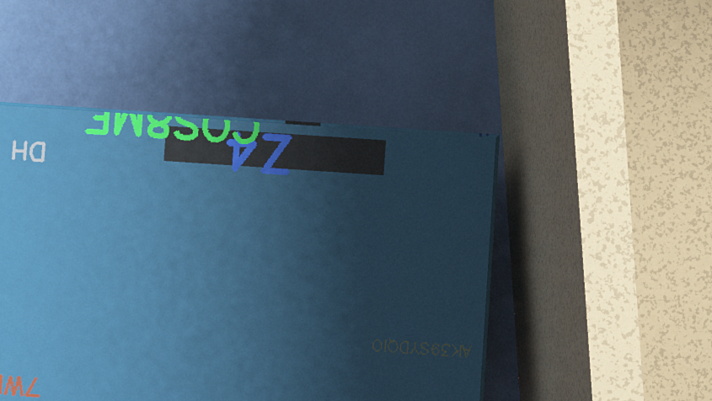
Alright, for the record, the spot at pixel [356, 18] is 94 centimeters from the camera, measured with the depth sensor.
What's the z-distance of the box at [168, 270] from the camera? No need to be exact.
84 centimeters.
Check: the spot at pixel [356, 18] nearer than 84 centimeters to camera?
No.
